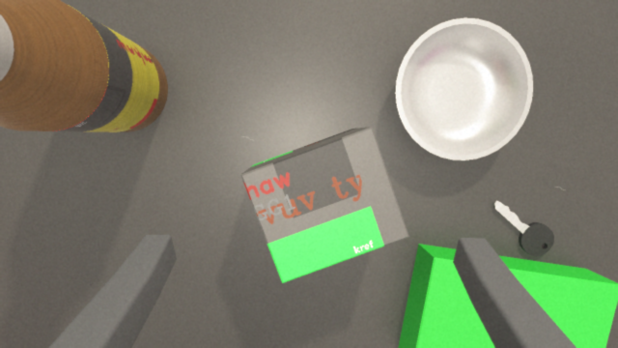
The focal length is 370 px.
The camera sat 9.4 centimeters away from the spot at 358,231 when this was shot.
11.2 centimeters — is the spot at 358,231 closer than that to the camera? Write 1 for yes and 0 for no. 1
